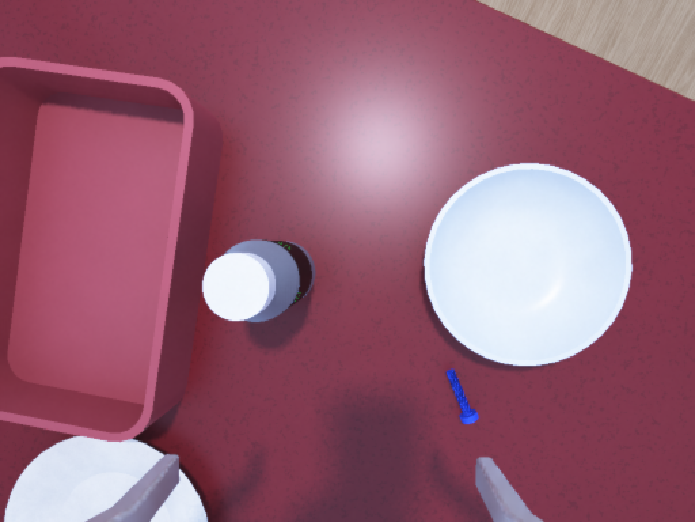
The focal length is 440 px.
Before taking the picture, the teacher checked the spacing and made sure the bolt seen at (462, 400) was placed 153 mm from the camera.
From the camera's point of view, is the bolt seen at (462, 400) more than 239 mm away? No.
